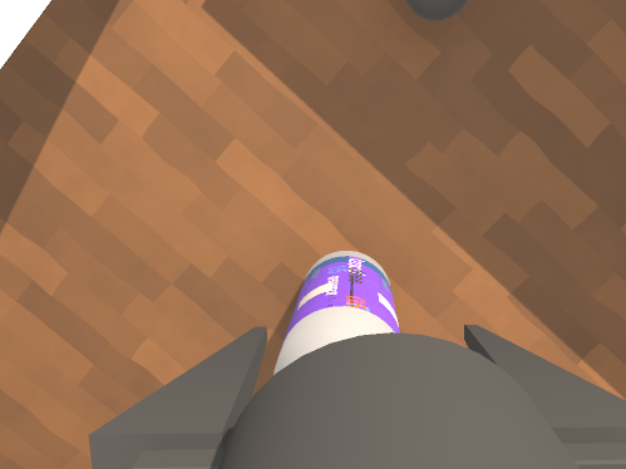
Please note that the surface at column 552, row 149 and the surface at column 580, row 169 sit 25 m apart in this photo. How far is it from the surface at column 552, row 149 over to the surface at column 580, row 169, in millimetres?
Roughly 25 mm. The 25 m figure must have the wrong number or unit.

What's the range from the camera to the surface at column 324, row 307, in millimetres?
240 mm

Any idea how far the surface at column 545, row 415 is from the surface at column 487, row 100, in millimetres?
257 mm

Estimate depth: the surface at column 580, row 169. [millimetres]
315 mm

